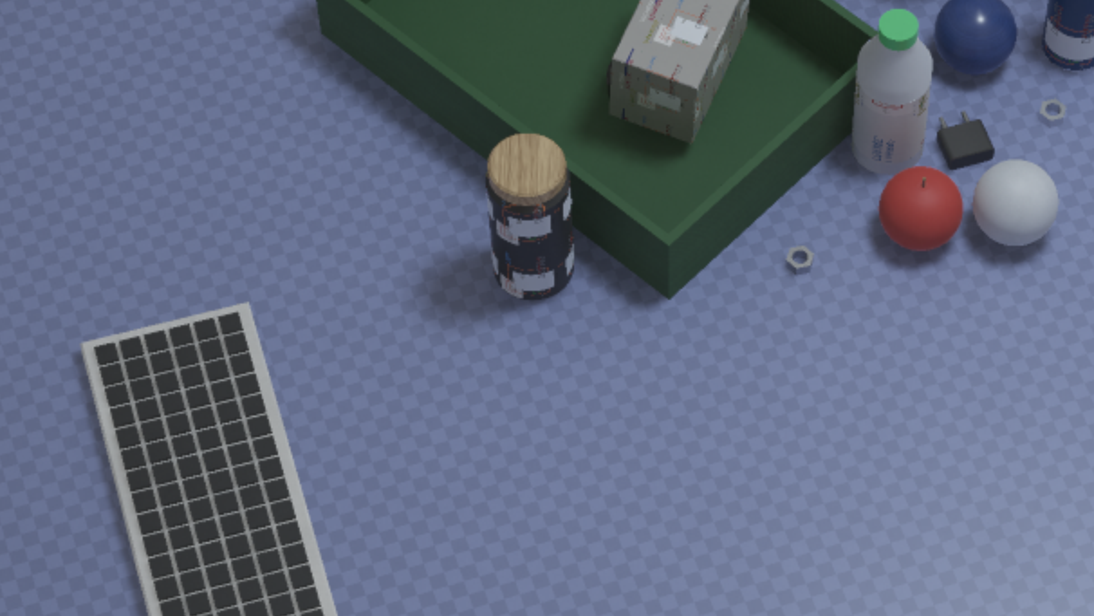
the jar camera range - 2.45 metres
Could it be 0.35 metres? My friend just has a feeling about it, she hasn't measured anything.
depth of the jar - 2.45 metres
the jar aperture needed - 0.06 metres
